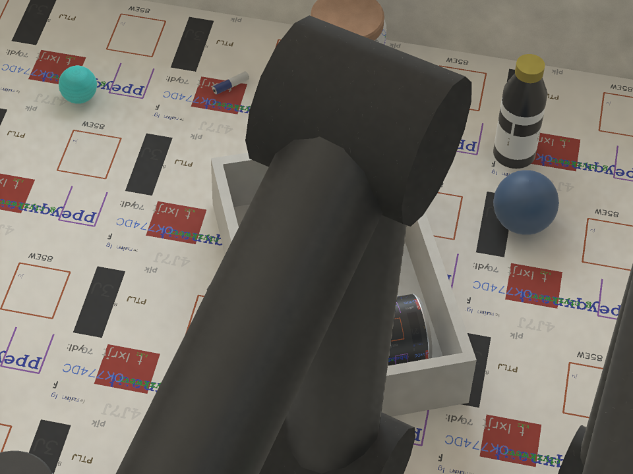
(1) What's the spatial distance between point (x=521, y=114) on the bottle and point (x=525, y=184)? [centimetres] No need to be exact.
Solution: 8
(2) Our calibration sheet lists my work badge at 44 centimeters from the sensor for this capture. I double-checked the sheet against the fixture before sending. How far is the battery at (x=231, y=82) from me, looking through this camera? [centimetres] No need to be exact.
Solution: 182
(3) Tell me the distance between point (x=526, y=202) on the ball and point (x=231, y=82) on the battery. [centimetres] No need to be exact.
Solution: 38
